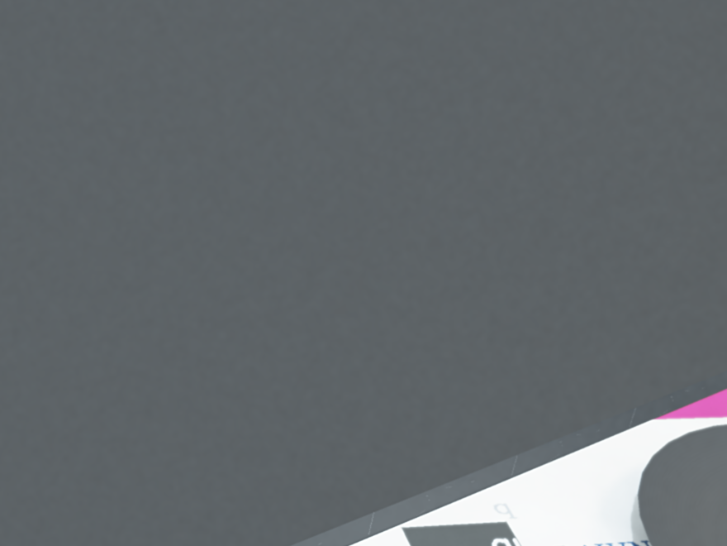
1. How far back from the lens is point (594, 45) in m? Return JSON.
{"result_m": 0.373}
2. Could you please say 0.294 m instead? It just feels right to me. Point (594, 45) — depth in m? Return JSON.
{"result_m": 0.373}
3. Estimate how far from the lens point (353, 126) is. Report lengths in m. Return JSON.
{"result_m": 0.322}
